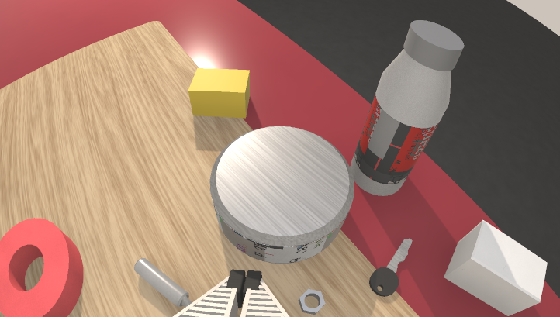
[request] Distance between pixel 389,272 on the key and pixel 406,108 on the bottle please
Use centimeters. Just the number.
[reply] 9.9
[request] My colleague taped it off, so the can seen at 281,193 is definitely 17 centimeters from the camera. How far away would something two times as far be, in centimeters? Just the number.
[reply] 34
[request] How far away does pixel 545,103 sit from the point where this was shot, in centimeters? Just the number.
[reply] 152.5
